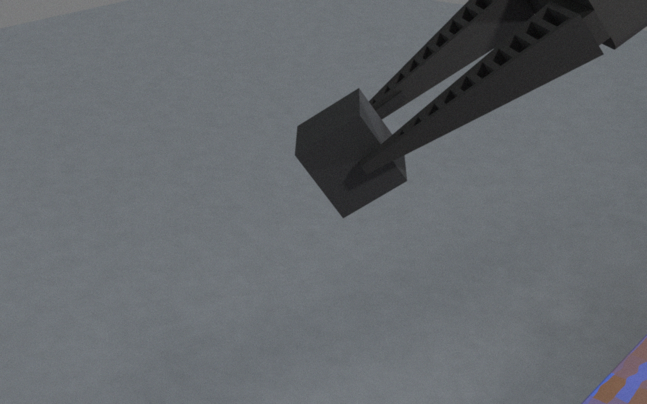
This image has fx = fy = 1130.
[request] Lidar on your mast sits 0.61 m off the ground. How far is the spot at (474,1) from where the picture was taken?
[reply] 0.48 m.
